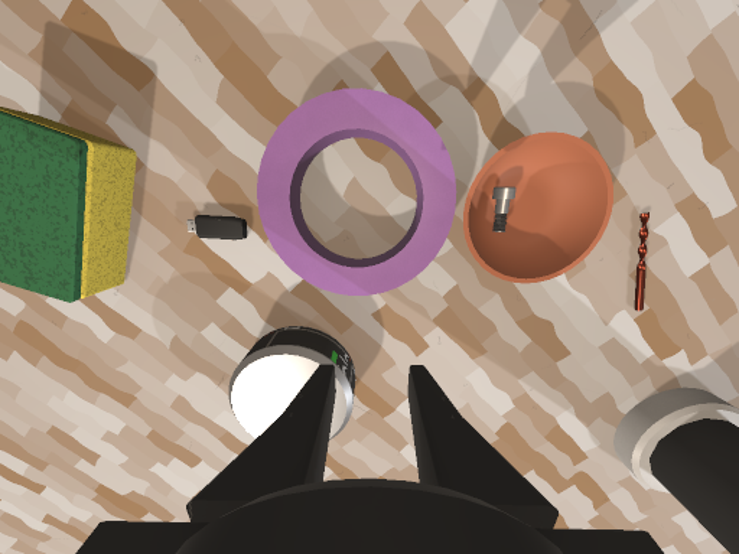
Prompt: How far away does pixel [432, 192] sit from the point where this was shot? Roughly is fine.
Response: About 6 inches from the camera.

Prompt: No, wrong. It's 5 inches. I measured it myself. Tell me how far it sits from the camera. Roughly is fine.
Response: 5 inches, going by the figure you gave.

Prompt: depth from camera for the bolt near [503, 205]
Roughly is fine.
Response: 5 inches from the camera.

